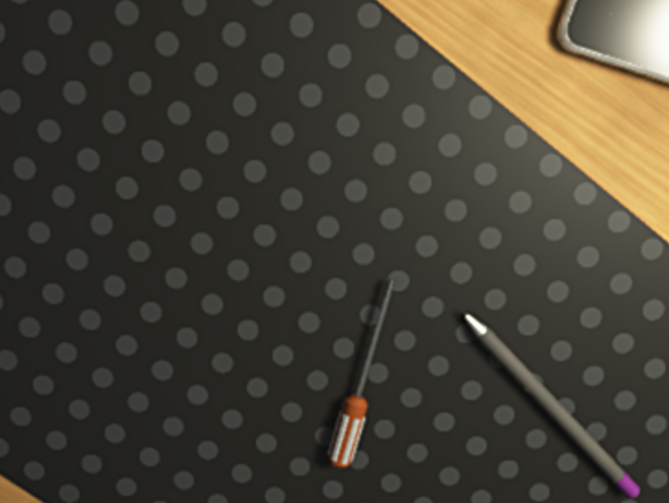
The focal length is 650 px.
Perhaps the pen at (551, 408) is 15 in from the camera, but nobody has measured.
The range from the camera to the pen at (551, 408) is 13.5 in.
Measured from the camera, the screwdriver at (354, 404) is 13.3 in away.
